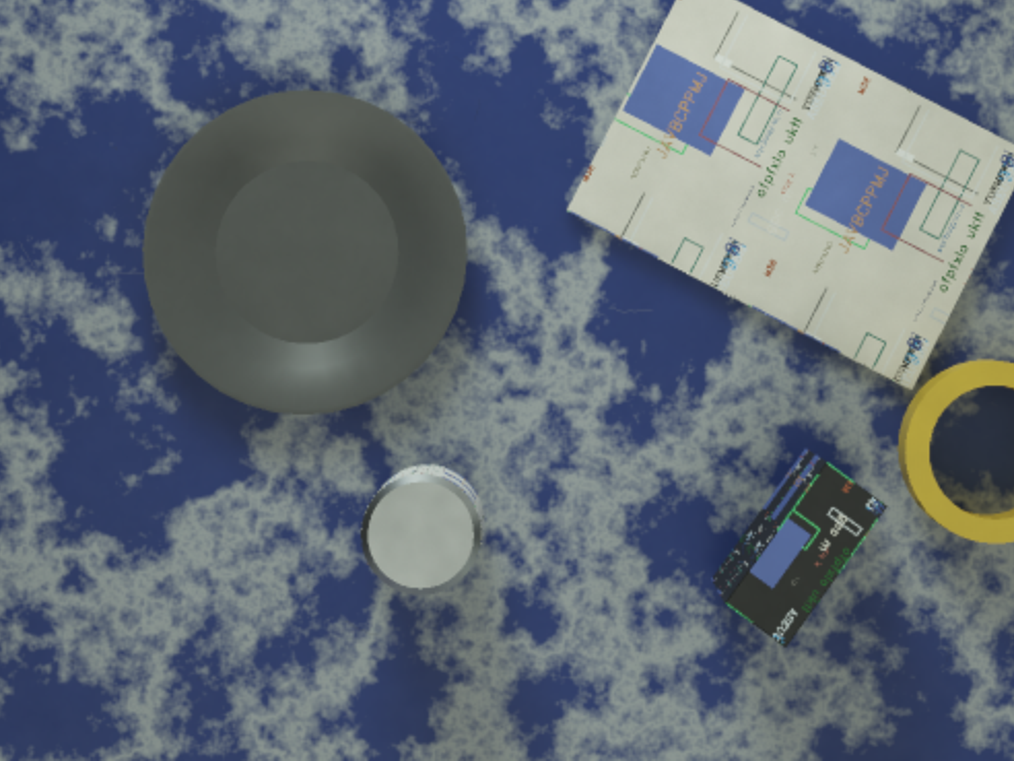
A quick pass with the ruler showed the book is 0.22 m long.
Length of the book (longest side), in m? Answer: 0.22 m
